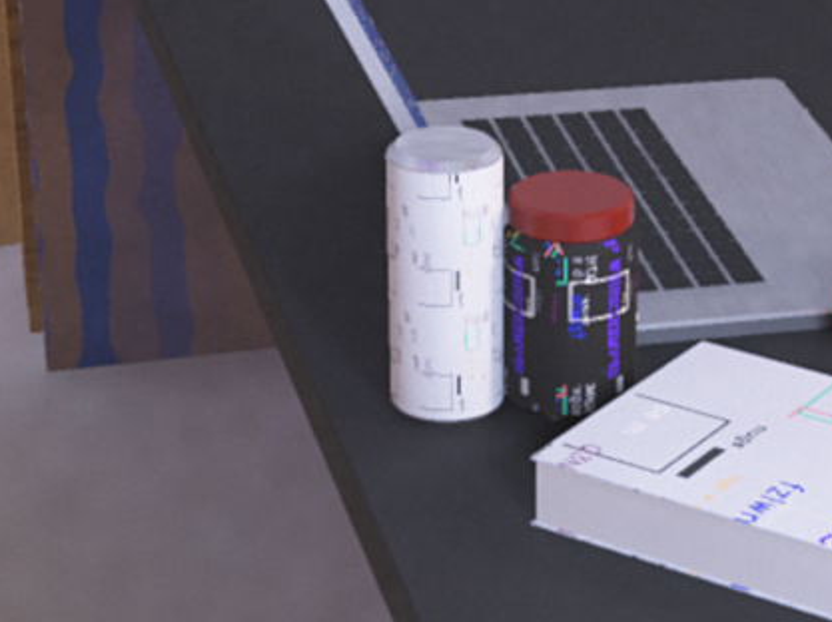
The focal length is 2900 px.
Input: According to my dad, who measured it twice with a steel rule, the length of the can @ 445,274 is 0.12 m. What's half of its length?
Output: 0.06 m
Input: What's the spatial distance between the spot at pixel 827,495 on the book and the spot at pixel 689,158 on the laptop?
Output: 0.39 m
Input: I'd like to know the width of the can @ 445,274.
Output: 0.04 m
